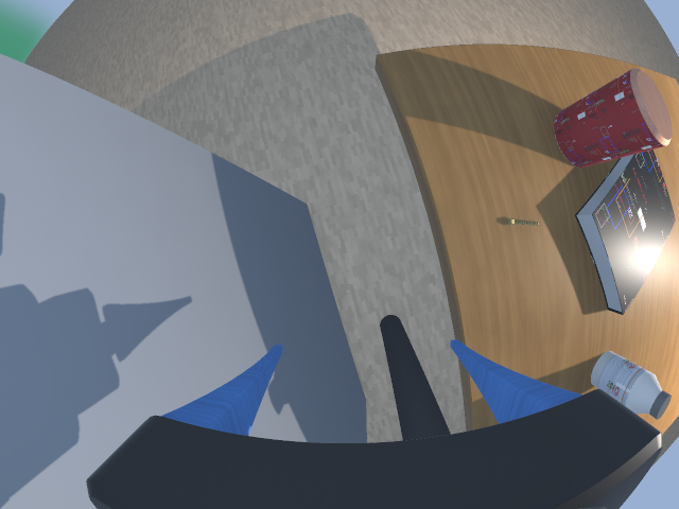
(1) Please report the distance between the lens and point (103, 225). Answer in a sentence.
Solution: Along the camera's viewing axis, point (103, 225) is 0.14 meters out.
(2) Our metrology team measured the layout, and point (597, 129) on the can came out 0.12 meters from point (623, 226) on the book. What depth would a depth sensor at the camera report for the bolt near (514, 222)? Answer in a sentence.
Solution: Seen from the camera, the bolt near (514, 222) lies at a depth of 0.2 meters.
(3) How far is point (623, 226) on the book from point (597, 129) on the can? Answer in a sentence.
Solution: The direct distance between point (623, 226) on the book and point (597, 129) on the can works out to 0.12 meters.
